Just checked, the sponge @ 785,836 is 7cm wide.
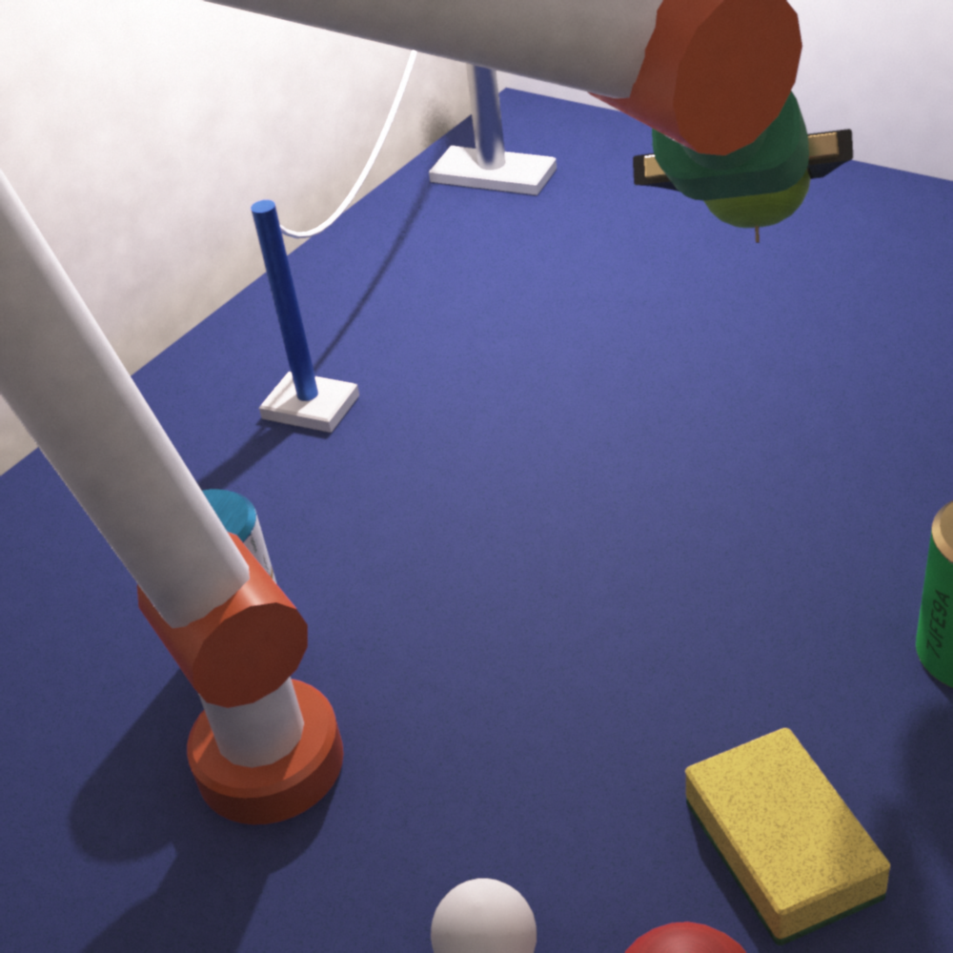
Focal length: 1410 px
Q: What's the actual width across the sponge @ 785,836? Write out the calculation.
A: True size = 7.0 cm (given)
So the width is 7.0 cm.
